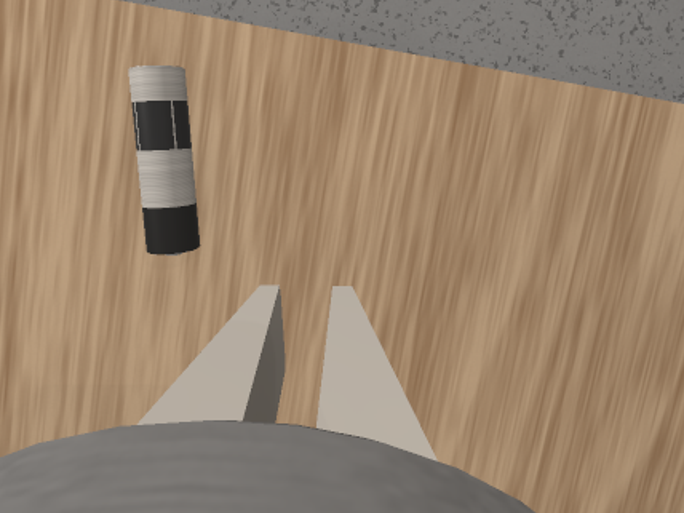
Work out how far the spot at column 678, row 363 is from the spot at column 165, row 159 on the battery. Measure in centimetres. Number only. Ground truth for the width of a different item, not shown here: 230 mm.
16.4
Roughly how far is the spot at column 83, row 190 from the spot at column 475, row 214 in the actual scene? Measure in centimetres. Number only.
11.4
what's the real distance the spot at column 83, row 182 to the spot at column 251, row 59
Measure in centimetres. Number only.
6
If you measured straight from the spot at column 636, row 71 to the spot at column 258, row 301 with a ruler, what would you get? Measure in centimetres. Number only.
13.6
